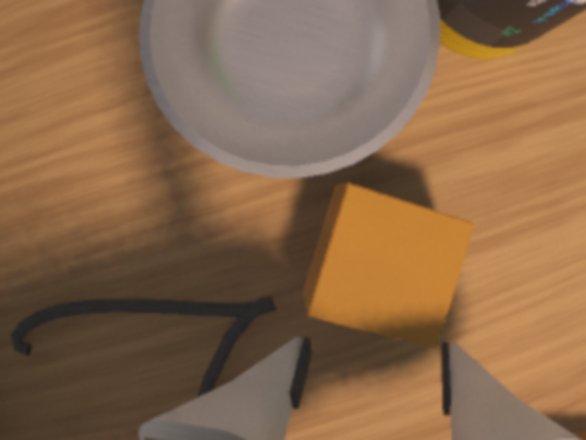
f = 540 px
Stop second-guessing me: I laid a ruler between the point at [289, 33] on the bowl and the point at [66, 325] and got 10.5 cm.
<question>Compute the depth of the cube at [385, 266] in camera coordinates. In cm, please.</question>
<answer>11.7 cm</answer>
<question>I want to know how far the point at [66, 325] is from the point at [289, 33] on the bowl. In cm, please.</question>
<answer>10.5 cm</answer>
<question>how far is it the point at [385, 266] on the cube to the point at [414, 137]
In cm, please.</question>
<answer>4.6 cm</answer>
